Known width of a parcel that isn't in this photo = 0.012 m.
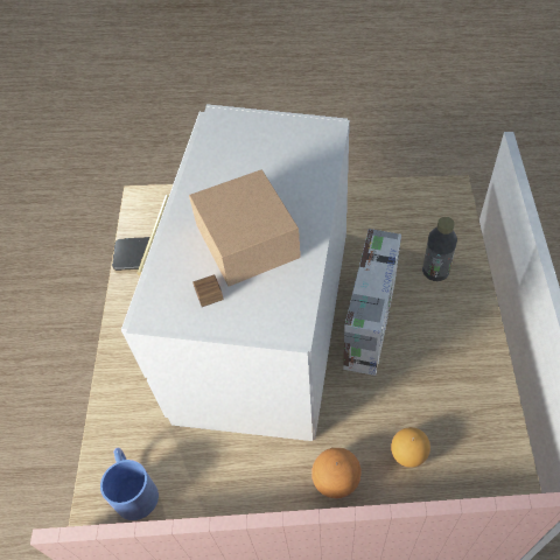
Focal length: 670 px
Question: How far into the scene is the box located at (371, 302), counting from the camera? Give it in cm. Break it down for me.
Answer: Physical span ≈ 6.5 cm
Opposite edges: (351, 297), (390, 305)
Span in the image = sqrt((390 - 351)^2 + (305 - 297)^2) = 40 px
Distance = focal length * physical span / span in the image = 670 * 6.5 / 40 = 108.9 cm
